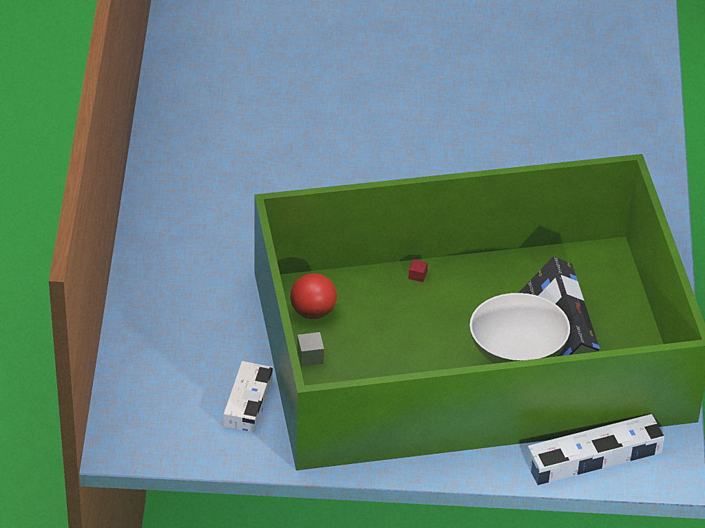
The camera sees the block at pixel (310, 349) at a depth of 3.91 metres.
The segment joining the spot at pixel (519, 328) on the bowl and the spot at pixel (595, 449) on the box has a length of 0.24 metres.
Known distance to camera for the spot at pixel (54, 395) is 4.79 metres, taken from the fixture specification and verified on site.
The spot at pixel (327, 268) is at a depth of 3.84 metres.
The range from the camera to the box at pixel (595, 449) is 3.57 metres.
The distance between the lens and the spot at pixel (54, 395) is 4.79 metres.
